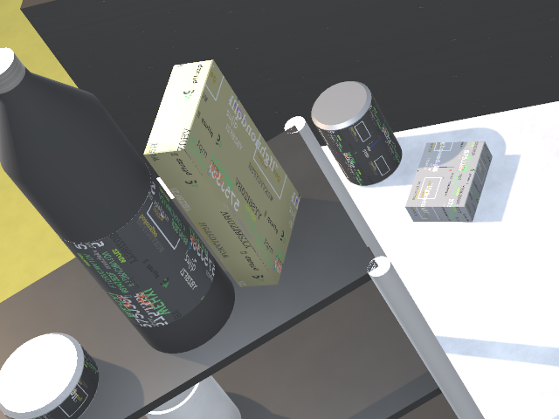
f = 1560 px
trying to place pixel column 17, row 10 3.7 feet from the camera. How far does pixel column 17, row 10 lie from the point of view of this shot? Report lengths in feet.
13.4 feet.
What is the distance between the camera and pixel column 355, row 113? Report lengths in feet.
5.8 feet.
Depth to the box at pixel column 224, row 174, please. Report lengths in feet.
4 feet.
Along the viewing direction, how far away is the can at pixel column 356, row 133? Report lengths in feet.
5.8 feet.
